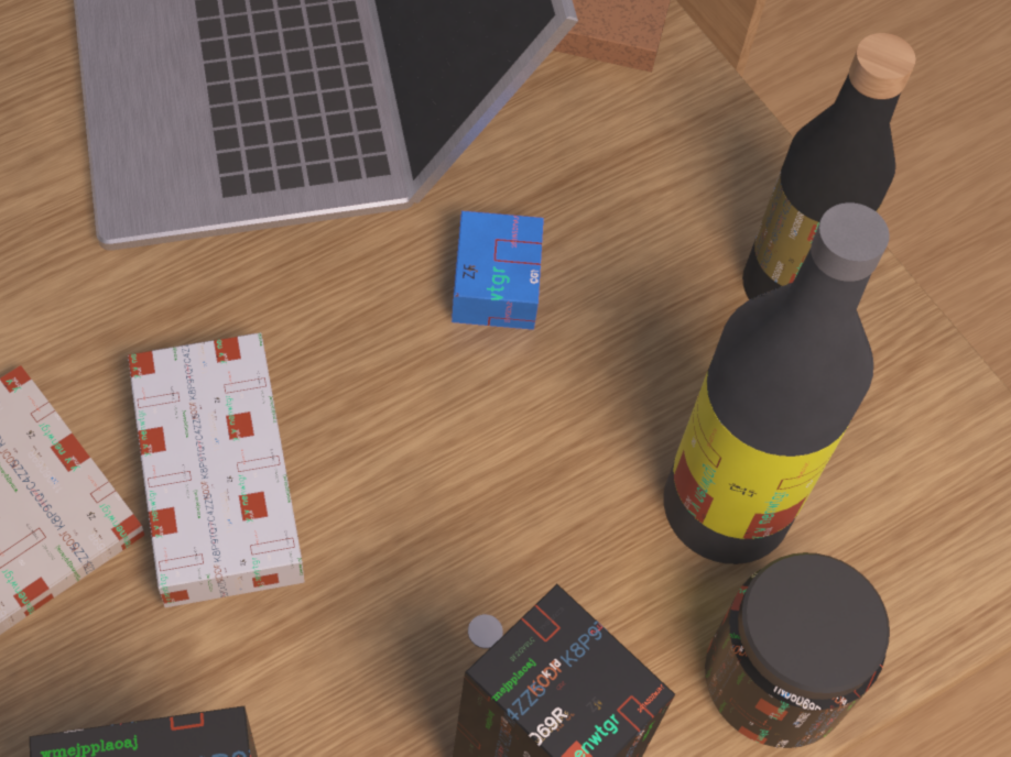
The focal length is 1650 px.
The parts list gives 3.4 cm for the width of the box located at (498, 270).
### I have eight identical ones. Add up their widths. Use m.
0.272 meters.

